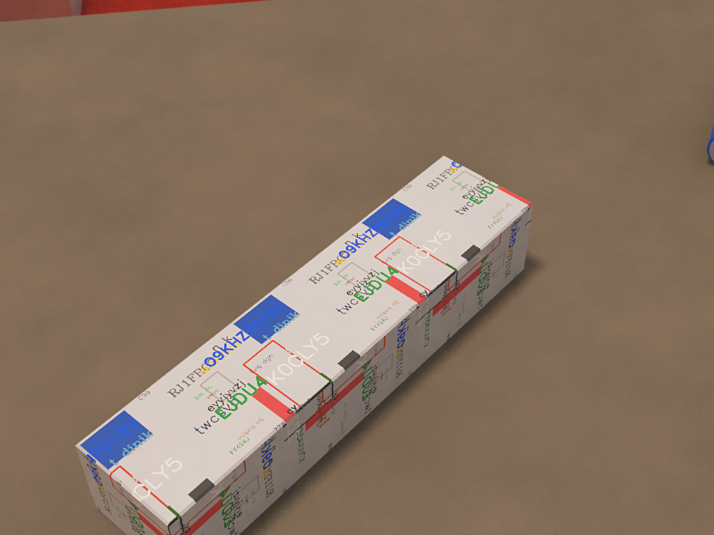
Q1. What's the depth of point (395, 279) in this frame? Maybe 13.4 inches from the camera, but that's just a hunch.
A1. 15.2 inches

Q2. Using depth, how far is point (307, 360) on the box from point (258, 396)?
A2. 0.8 inches

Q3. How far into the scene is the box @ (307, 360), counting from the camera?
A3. 14.2 inches

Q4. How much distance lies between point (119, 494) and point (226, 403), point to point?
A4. 1.7 inches

